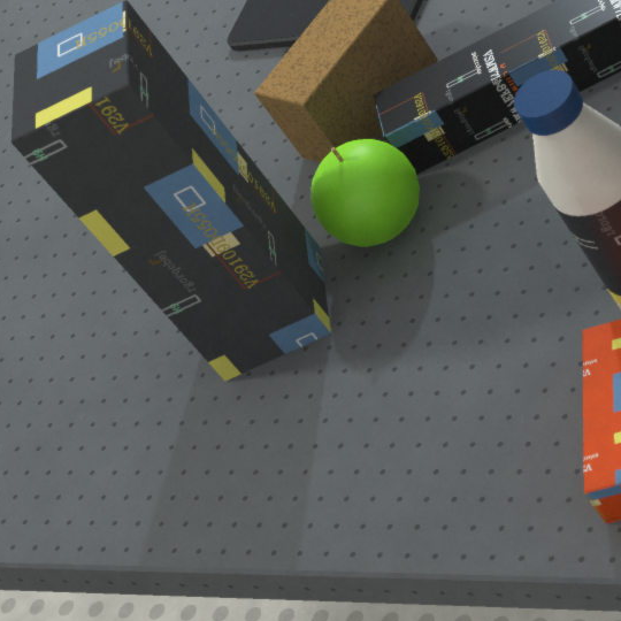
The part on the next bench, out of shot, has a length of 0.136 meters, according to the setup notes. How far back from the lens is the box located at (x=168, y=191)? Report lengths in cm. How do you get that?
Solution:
Real span ≈ 21.9 cm
Opposite edges: (45, 40), (288, 351)
Span in the image = √((288 − 45)² + (351 − 40)²) = 395 px
Focal length ≈ 2010 px
Depth = focal length × real span ÷ span in the image = 2010 × 21.9 ÷ 395 = 111.4 cm
